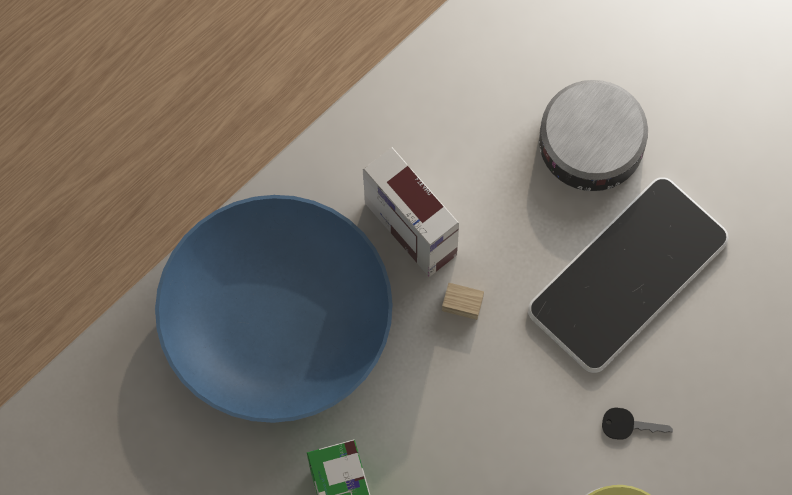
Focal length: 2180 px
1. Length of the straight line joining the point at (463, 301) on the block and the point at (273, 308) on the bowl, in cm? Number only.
15
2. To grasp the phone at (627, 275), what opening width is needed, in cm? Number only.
8
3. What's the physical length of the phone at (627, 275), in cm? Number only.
16
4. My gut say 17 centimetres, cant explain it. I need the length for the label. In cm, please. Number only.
16
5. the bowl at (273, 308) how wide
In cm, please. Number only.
18
